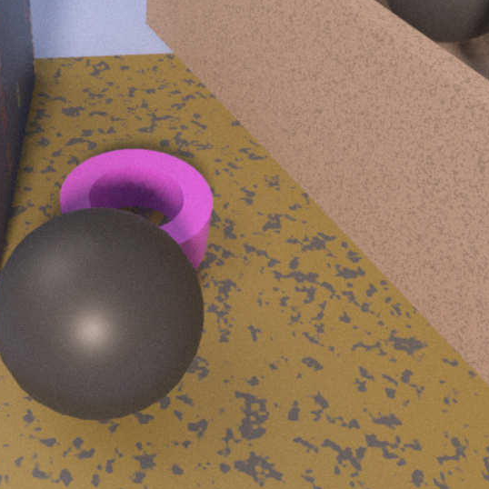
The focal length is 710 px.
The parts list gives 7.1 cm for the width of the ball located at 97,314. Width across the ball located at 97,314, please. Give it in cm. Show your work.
Actual size = 7.1 cm (given)
No estimate is needed, so the answer is 7.1 cm.
